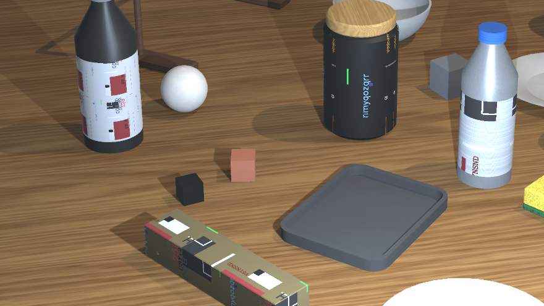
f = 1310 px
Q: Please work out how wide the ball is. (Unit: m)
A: Around 0.06 metres.
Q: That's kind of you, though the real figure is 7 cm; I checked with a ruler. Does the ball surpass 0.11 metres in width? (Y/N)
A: N.
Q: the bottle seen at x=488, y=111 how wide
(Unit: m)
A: Around 0.07 metres.
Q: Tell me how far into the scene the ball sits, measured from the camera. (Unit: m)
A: Around 1.97 metres.
